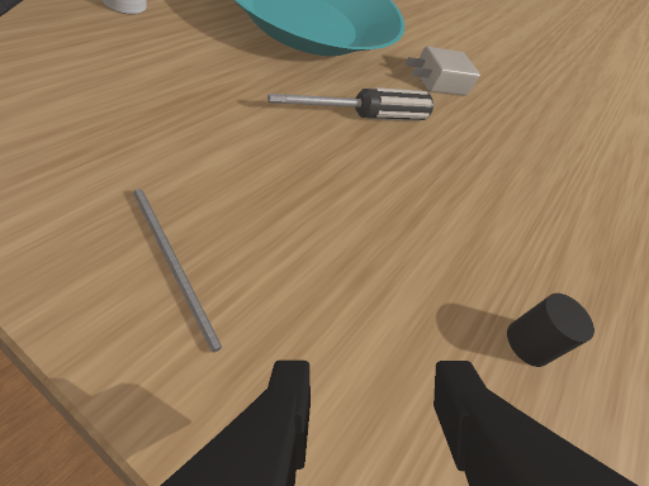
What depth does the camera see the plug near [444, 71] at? Approximately 31.9 centimetres
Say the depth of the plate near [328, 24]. Approximately 34 centimetres
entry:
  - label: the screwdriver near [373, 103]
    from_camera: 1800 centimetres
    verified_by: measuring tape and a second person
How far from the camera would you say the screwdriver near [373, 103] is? 1800 centimetres can't be right. It looks like about 27 centimetres.
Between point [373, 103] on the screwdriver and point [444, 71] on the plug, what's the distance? Approximately 8.4 centimetres
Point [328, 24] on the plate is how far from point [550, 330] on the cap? Approximately 27.2 centimetres
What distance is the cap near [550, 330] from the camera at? Approximately 18.7 centimetres
